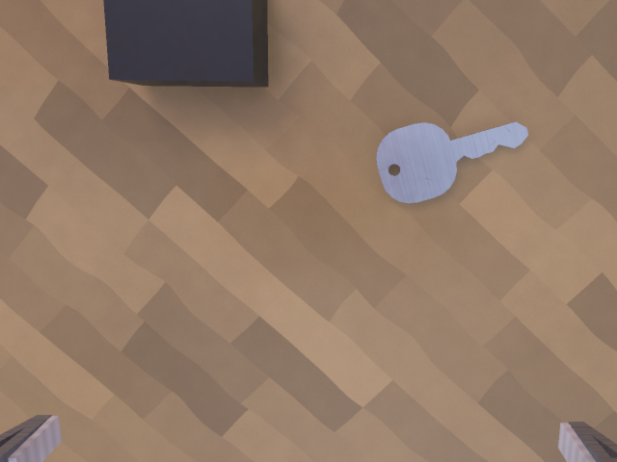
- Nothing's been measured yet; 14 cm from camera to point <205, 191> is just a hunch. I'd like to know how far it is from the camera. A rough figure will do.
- 18 cm
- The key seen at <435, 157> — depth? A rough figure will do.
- 17 cm
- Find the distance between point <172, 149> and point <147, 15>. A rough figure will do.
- 5 cm
